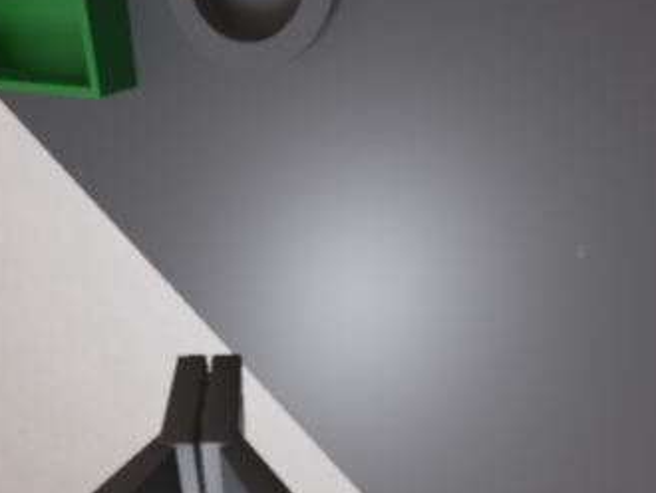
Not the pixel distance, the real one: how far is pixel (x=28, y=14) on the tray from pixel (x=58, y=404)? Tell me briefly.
Around 208.3cm, point to point.
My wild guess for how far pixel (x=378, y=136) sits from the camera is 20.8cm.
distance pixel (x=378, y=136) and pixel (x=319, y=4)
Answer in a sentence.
That's roughly 9cm.
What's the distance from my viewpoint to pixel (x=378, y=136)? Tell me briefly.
33.2cm from the camera.
